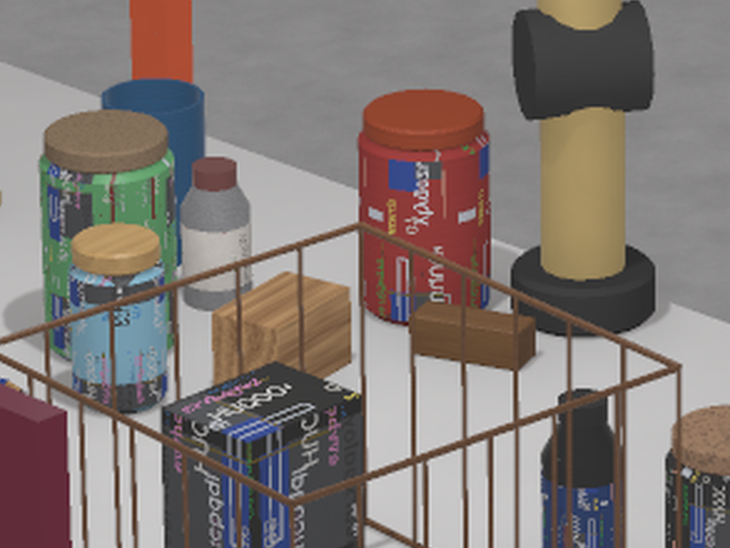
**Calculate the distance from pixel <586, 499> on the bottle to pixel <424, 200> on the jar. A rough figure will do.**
0.4 m

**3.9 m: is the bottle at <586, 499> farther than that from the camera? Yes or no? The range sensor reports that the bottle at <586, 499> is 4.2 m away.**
yes

